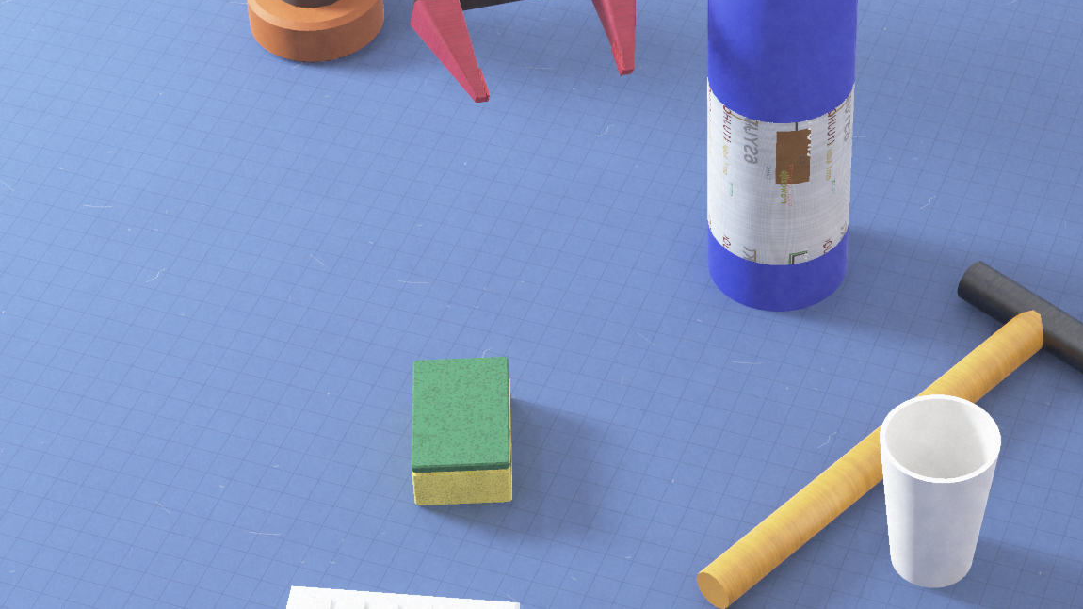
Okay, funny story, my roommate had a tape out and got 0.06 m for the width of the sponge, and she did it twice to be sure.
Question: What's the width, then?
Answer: 0.06 m wide.

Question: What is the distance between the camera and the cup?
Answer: That's 1.73 m.

